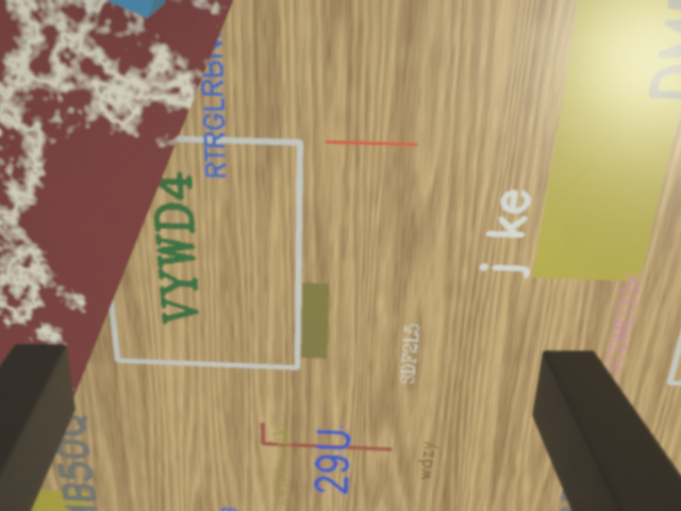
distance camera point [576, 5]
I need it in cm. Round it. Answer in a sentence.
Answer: Point [576, 5] sits about 35 centimeters away.
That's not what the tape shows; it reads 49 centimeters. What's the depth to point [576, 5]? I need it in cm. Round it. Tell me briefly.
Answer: Based on your figure, 49 centimeters.
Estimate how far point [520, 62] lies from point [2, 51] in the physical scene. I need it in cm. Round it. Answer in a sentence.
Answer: It comes to 33 centimeters.
